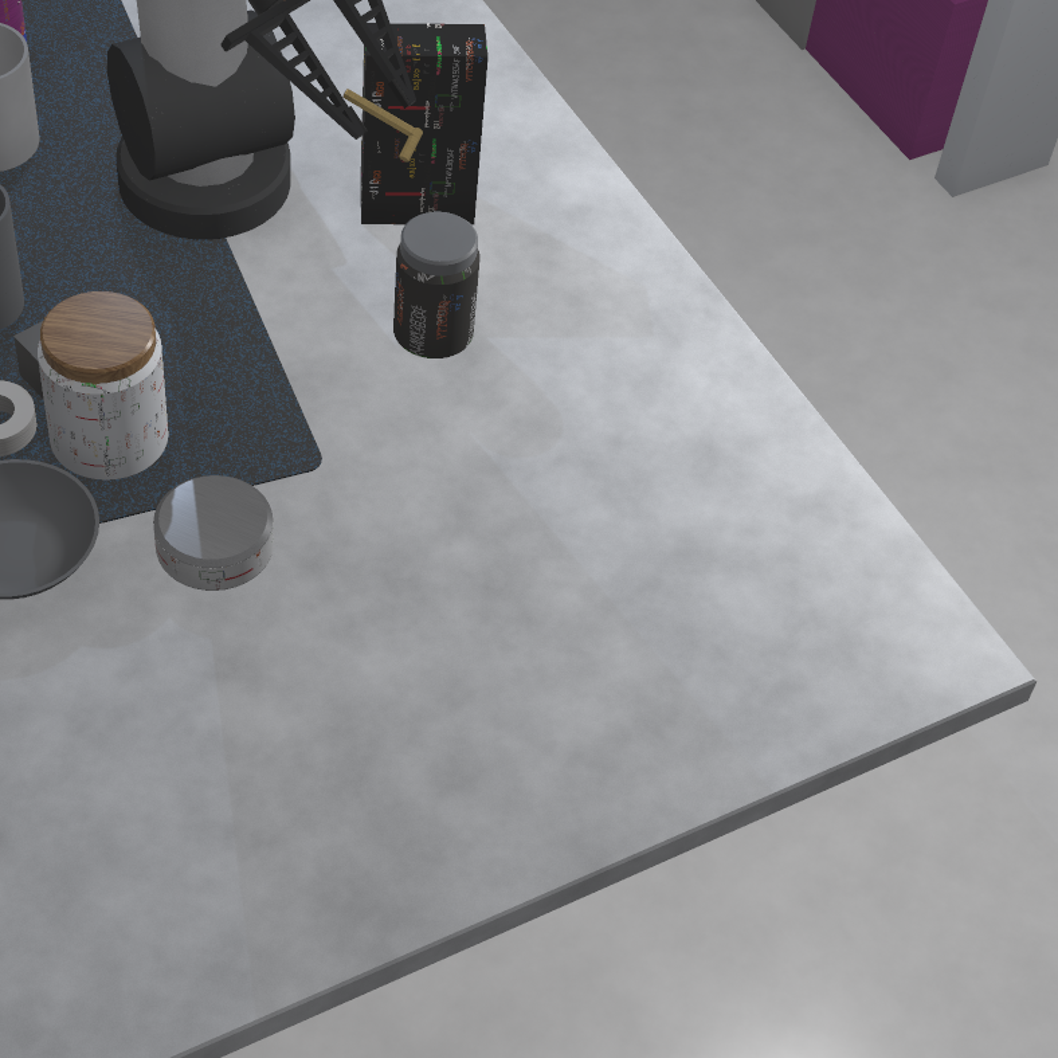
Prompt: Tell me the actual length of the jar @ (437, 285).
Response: About 0.11 metres, I think.

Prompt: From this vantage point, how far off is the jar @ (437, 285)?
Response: Roughly 1.59 metres from the viewpoint.

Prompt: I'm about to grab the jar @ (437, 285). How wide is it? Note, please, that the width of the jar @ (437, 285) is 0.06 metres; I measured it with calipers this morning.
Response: 0.06 metres

